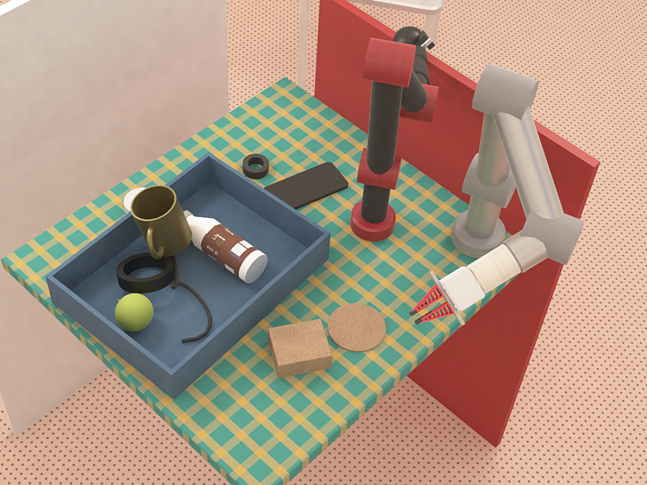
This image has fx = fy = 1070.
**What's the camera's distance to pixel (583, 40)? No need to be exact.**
3.8 m

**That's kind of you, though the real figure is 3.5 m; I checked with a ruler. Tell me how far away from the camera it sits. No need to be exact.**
3.5 m

